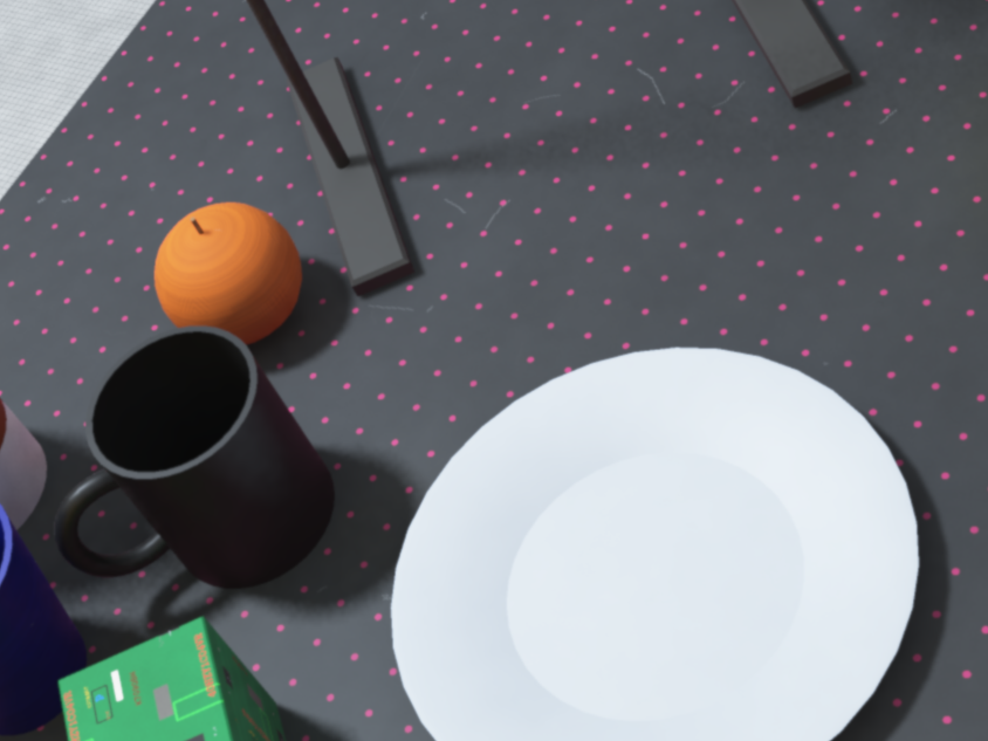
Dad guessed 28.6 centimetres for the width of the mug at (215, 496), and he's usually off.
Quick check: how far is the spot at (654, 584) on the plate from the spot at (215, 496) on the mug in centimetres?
18.4

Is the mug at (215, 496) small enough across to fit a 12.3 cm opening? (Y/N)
Y.

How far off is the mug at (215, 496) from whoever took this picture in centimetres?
82

